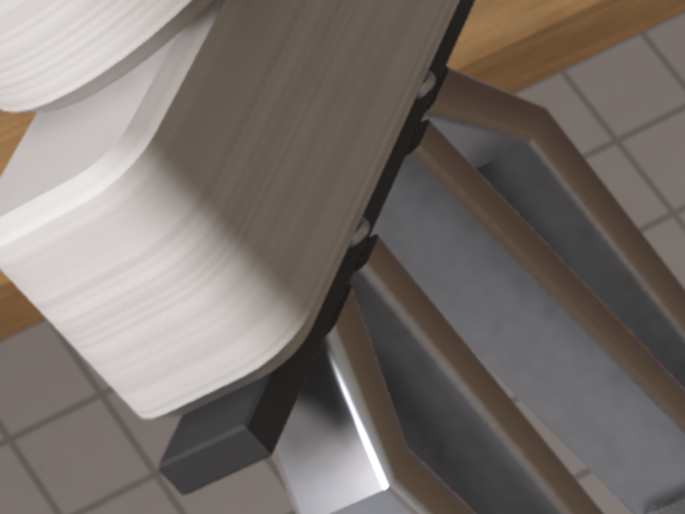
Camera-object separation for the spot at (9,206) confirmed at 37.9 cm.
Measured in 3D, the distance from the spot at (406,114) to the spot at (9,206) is 4.9 cm.
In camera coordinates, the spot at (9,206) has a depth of 37.9 cm.
